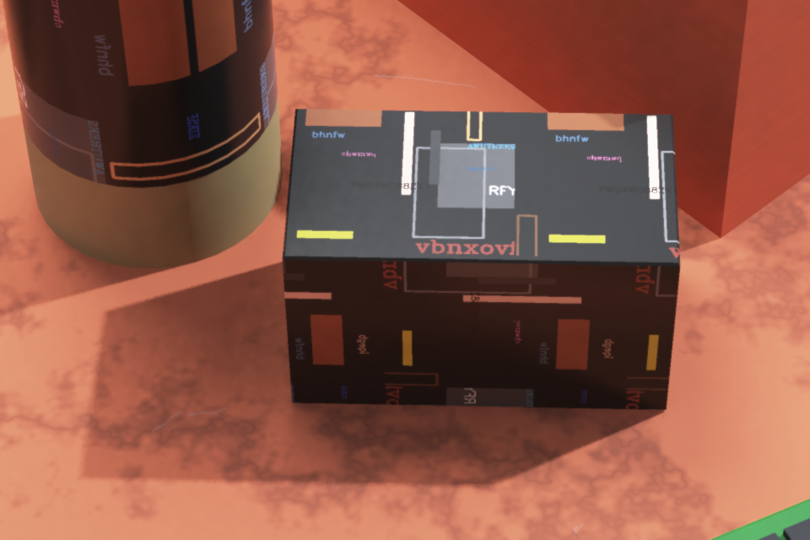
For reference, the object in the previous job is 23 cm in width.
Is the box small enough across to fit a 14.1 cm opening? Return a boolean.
true

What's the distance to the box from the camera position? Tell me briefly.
Relative to the camera, the box sits at a depth of 81.1 cm.

